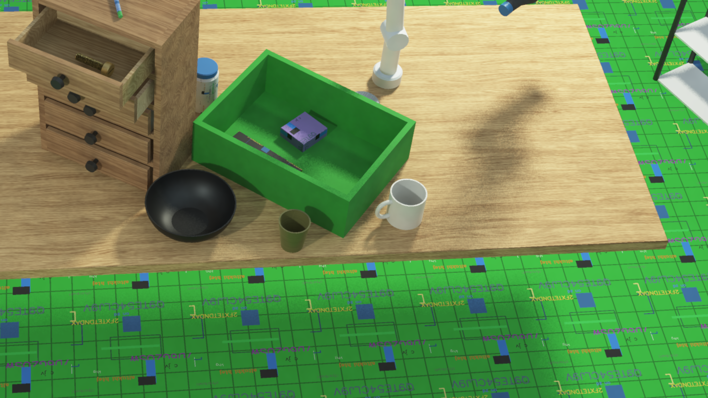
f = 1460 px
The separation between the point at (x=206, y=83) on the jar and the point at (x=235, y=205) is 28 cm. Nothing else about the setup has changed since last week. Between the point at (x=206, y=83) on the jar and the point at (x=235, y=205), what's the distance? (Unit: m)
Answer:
0.28
